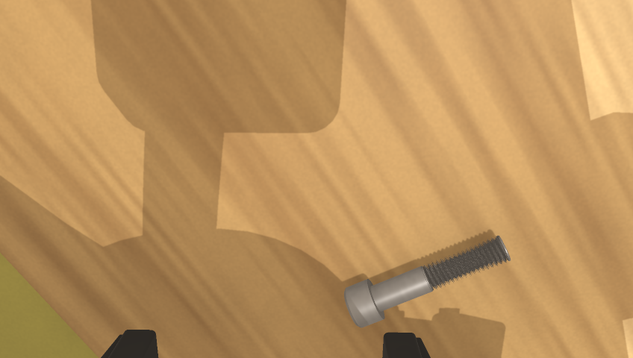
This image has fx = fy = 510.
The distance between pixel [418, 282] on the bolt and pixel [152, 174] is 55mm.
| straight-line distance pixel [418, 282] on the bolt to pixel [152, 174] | 55mm |
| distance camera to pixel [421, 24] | 88mm |
